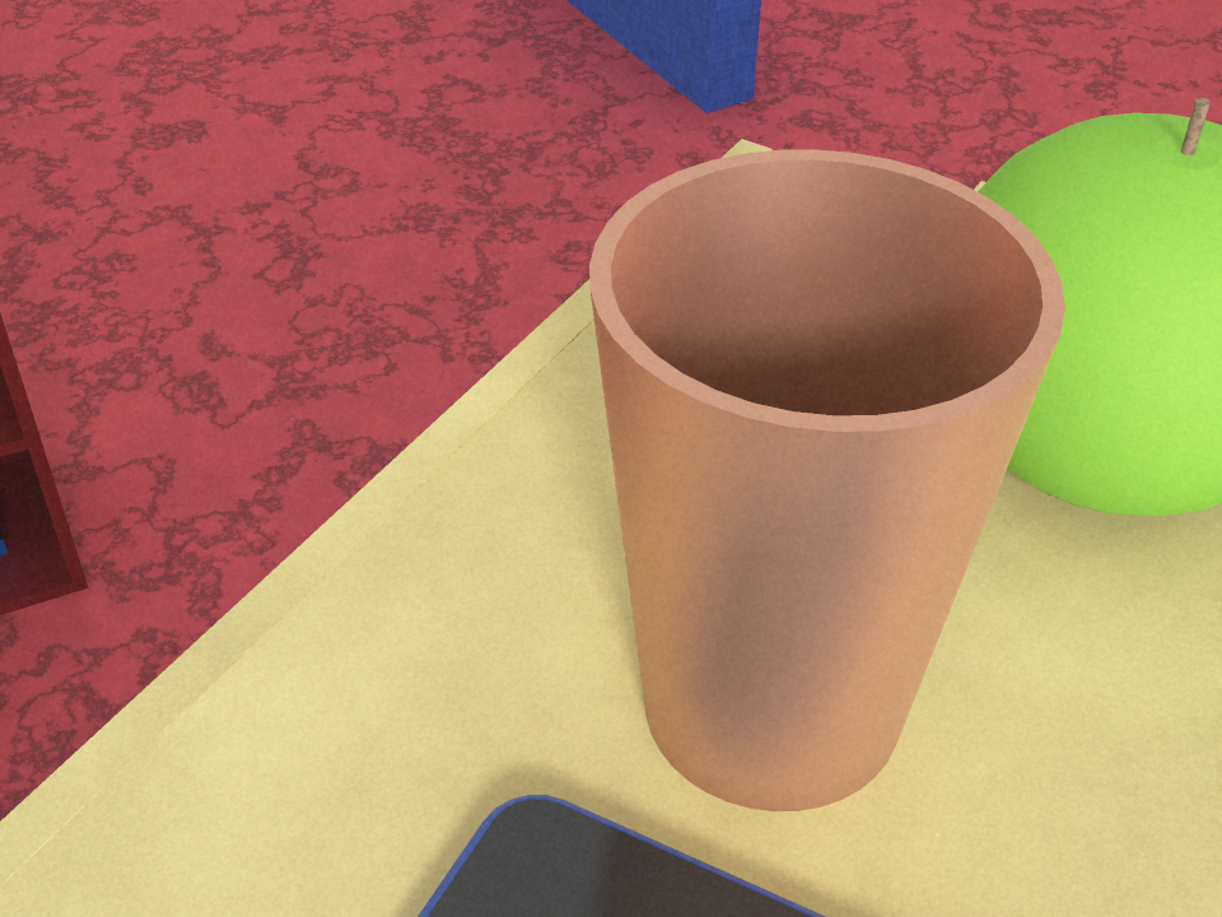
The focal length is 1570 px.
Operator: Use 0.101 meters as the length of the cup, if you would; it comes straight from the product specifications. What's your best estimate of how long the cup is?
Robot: 0.101 meters.
